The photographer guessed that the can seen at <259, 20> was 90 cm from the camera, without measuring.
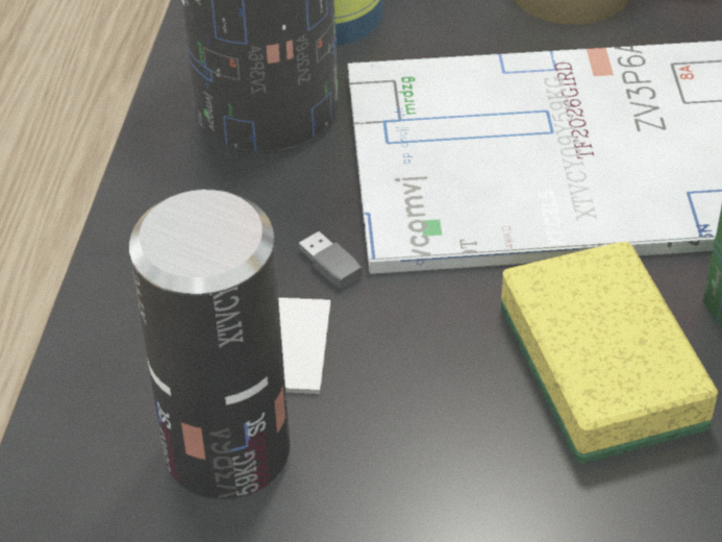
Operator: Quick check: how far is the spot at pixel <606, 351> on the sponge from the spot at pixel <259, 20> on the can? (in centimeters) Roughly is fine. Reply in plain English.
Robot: 22 cm
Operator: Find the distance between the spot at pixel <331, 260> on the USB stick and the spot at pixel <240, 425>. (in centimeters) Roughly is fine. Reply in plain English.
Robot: 14 cm
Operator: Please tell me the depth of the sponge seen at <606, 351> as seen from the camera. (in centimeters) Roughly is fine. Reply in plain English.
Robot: Close to 71 cm.
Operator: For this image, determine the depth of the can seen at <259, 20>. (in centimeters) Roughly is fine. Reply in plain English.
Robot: Approximately 77 cm.
